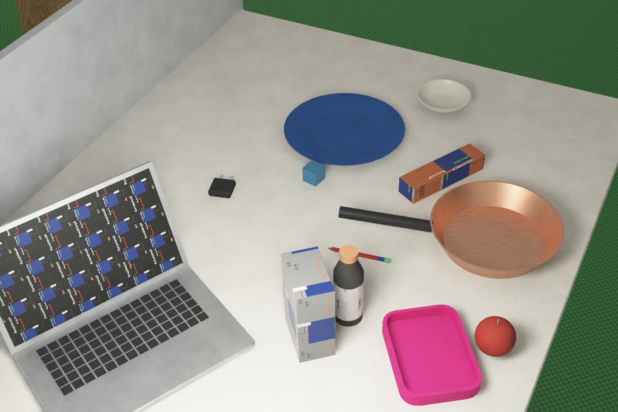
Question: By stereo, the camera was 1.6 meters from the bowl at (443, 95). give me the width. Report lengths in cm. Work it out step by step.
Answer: Distance ≈ 160.0 cm (your figure)
Opposite edges: (417, 95), (470, 95)
Size in the image = 470 - 417 = 53 px
Focal length ≈ 860 px
Real size = distance · size in the image / focal length = 160.0 · 53 / 860 = 9.9 cm
